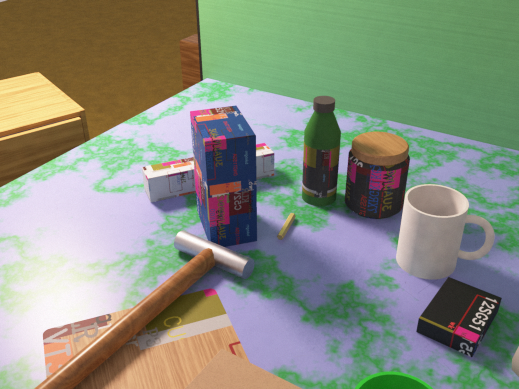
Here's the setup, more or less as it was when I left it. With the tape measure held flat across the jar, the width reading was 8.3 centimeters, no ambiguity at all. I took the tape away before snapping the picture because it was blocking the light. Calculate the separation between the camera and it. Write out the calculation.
Real size ≈ 8.3 cm (your figure)
Edges: (347, 172), (407, 177)
Apparent size = √((407 − 347)² + (177 − 172)²) = 60 px
Focal length ≈ 590 px
Distance from the camera = focal length × real size ÷ apparent size = 590 × 8.3 ÷ 60 = 81.6 cm
